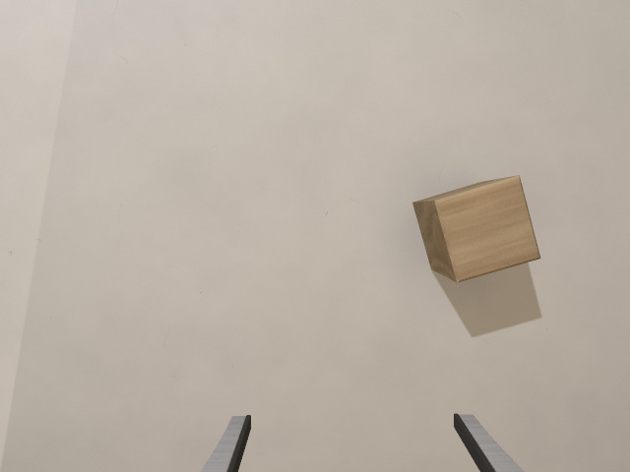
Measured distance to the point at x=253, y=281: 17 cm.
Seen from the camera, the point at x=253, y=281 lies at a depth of 17 cm.
